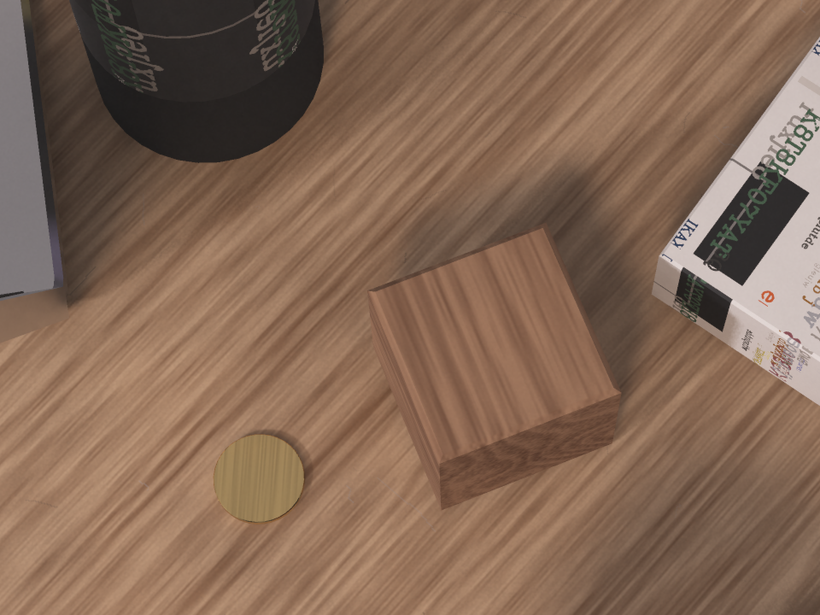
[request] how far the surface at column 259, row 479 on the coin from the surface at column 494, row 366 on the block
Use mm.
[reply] 74 mm.
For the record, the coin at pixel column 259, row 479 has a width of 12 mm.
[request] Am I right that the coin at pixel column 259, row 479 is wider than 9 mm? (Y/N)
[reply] Y.
